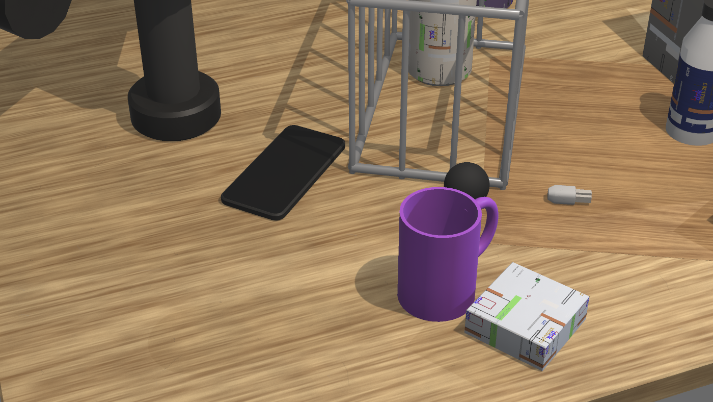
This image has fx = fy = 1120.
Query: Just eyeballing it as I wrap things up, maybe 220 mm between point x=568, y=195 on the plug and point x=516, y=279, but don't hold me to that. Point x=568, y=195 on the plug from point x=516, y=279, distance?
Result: 151 mm
